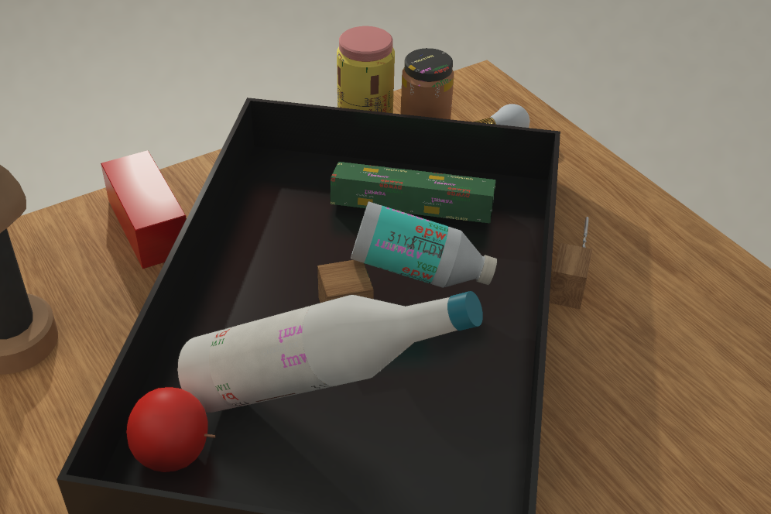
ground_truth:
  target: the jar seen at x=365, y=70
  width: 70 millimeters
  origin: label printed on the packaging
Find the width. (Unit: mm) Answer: 70
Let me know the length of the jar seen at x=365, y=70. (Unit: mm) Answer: 102
